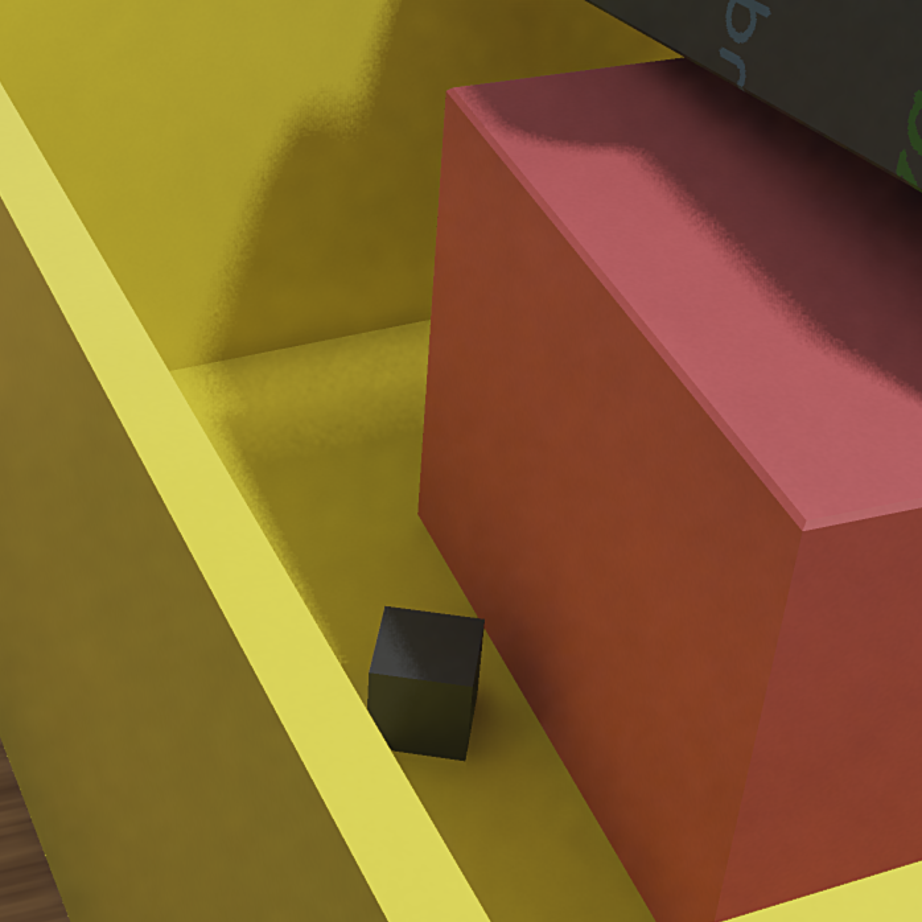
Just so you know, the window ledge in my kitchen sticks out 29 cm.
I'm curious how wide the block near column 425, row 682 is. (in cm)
1.7 cm
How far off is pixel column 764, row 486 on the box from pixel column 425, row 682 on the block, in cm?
8.6 cm
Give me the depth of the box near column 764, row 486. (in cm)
23.8 cm
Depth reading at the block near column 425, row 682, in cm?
31.2 cm
